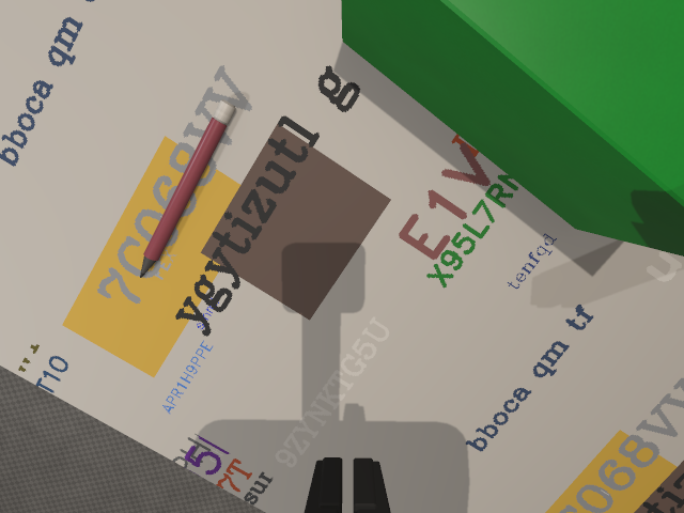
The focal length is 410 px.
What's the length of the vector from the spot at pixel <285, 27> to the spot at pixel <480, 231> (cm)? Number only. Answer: 13
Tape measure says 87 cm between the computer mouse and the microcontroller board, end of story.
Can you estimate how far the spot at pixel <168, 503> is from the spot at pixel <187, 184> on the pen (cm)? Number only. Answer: 117.7
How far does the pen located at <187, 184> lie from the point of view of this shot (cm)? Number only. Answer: 18.9
